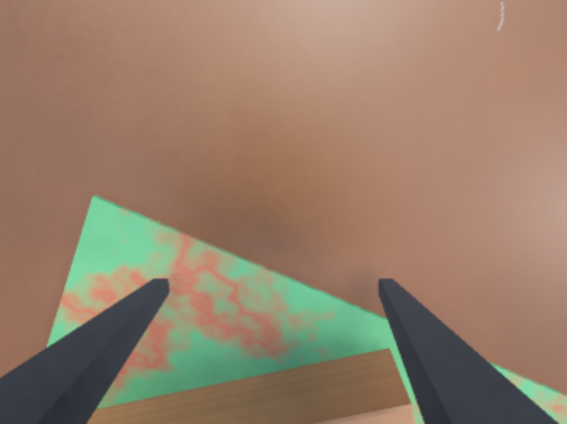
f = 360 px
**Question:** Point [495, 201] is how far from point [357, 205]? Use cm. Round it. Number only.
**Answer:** 5

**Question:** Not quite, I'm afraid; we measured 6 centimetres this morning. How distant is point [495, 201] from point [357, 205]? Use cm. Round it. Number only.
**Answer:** 6

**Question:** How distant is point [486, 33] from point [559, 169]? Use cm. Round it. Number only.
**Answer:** 7

